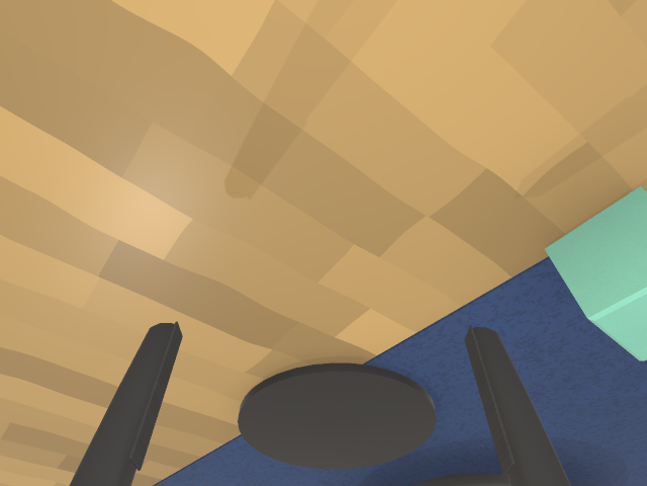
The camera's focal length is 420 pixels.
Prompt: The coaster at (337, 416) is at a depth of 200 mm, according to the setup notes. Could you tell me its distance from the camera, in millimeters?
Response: 200

